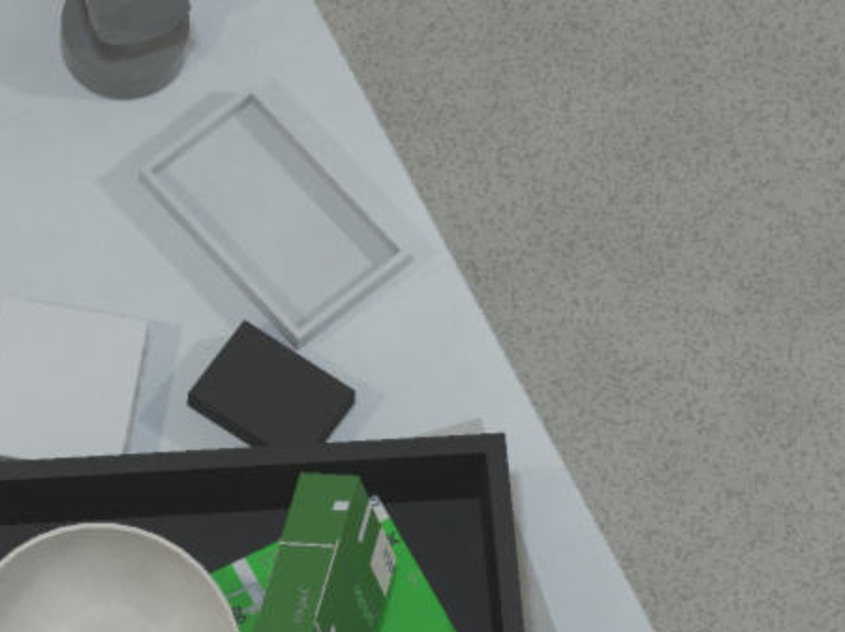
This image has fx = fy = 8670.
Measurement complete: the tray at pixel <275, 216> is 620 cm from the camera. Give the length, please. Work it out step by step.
Depth ~ 620.0 cm (from the question)
Opposite edges: (192, 127), (356, 303)
Span in the image = sqrt((356 - 192)**2 + (303 - 127)**2) = 241 px
Real span = depth * span in the image / focal length = 620.0 * 241 / 8670 = 17.2 cm
